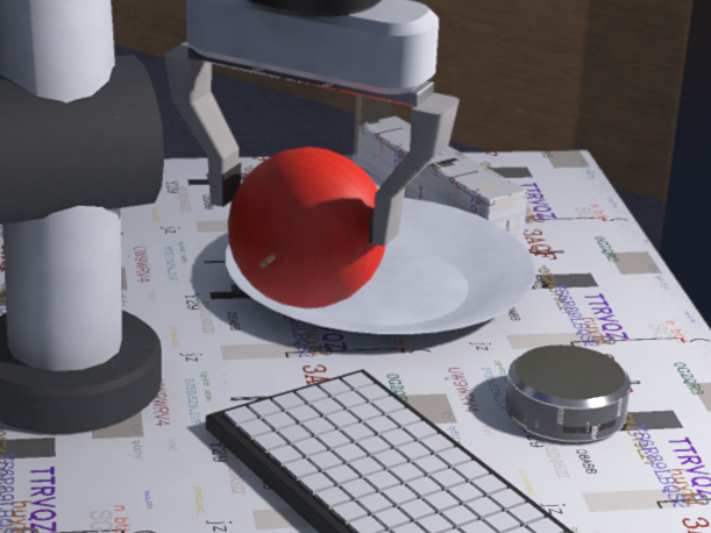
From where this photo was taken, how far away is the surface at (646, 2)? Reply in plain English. The depth at the surface at (646, 2) is 381.8 centimeters.
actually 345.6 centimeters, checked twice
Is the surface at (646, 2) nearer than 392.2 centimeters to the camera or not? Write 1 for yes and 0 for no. 1
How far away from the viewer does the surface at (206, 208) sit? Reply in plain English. Seen from the camera, the surface at (206, 208) lies at a depth of 144.3 centimeters.
